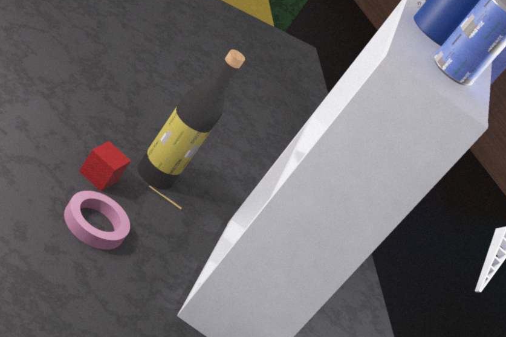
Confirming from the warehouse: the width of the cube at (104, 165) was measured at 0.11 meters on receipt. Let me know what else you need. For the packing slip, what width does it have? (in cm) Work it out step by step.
Real size ≈ 11.0 cm (your figure)
Answer: 11.0 cm
